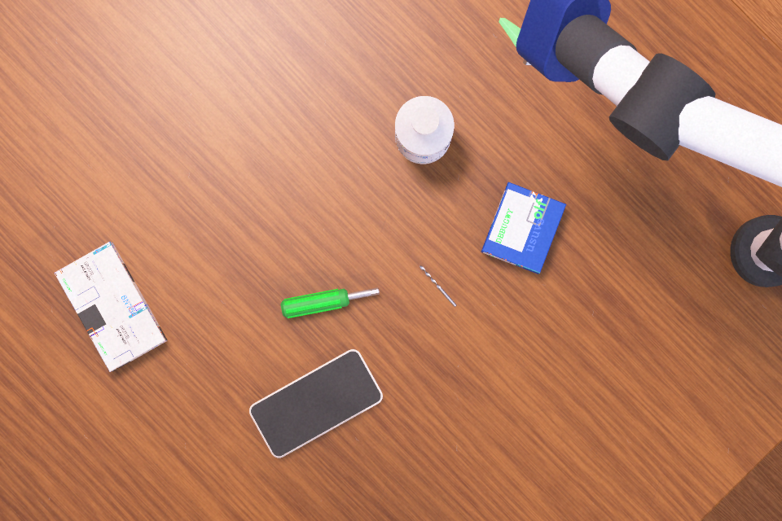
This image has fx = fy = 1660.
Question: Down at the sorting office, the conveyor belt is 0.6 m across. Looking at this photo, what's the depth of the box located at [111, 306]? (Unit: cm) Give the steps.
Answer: True size ≈ 7.5 cm
Opposite edges: (82, 322), (139, 290)
Size in the image = √((139 − 82)² + (322 − 290)²) = 65 px
Distance = focal length × true size ÷ size in the image = 1660 × 7.5 ÷ 65 = 191.5 cm
